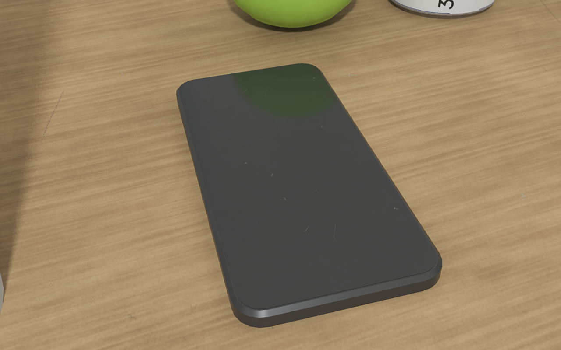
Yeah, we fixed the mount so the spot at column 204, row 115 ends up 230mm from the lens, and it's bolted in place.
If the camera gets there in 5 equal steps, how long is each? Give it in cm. 4.6 centimetres
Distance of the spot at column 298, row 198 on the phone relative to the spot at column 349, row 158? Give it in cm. Approximately 2.6 centimetres
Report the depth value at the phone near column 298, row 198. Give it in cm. Approximately 19.2 centimetres
